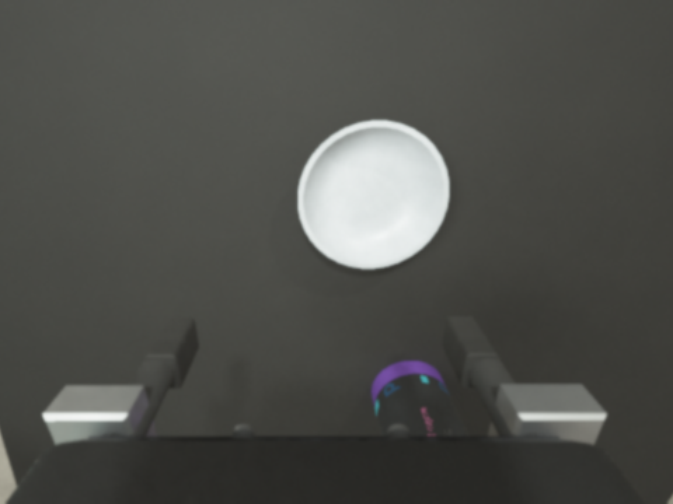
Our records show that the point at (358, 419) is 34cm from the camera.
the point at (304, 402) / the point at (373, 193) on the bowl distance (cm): 19.2
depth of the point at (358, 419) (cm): 34
